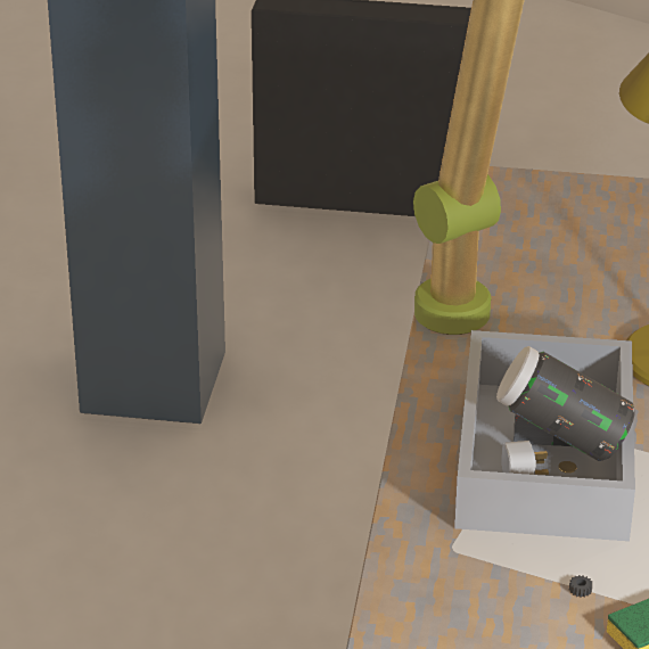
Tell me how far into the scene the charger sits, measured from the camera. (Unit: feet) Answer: 7.6 ft.
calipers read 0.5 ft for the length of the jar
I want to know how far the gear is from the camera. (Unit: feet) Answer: 7.1 ft.
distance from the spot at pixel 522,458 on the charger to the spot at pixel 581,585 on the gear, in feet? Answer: 0.6 ft.
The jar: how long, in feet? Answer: 0.5 ft.
